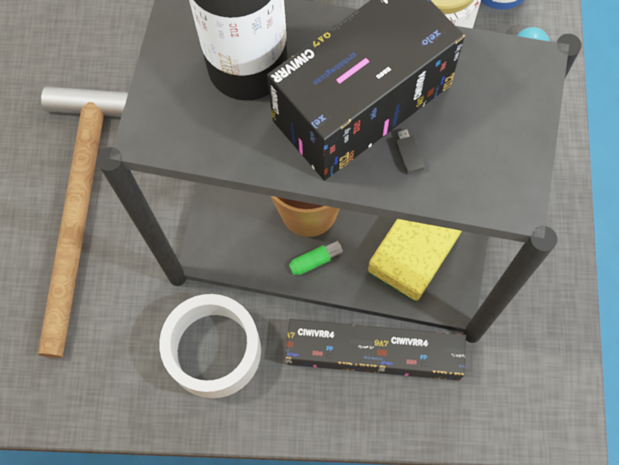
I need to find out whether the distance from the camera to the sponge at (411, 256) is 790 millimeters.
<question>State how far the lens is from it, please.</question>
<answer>928 millimeters</answer>
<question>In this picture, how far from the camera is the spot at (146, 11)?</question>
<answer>1079 millimeters</answer>
